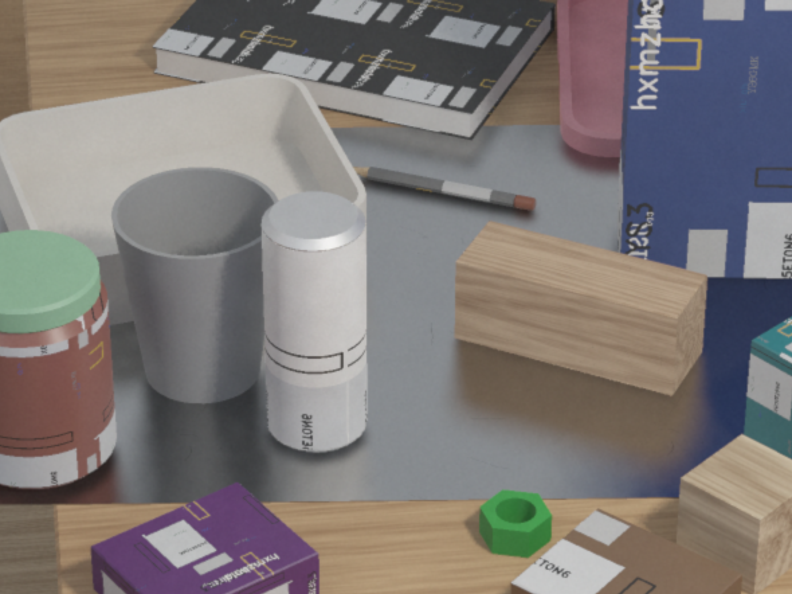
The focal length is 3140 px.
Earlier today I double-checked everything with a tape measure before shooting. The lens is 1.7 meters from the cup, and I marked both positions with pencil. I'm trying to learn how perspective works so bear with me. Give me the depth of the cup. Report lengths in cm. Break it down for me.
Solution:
Depth ≈ 170.0 cm (as stated)
So the depth is 170.0 cm.
